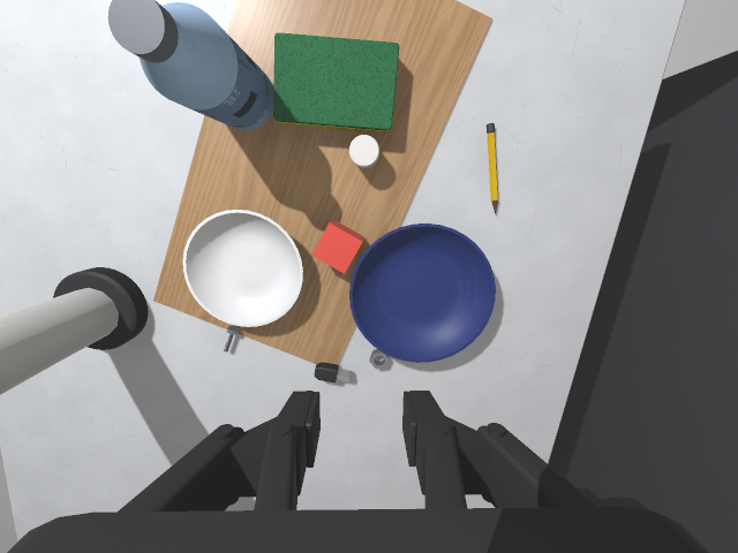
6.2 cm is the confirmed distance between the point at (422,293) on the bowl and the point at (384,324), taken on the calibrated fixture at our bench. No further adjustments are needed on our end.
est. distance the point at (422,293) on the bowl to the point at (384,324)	6.2 cm
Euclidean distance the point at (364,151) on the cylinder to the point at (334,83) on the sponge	7.3 cm
